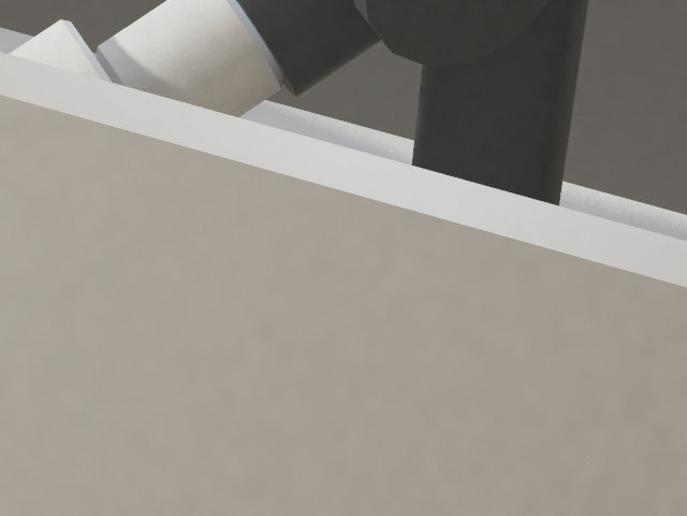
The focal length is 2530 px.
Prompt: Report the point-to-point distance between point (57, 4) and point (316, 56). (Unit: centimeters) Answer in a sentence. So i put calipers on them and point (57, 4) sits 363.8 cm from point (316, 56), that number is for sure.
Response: I get 363.8 cm.

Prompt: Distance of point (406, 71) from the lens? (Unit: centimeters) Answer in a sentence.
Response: It's 463.4 cm away.

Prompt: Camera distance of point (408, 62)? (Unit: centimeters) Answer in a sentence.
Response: The depth is 466.2 cm.

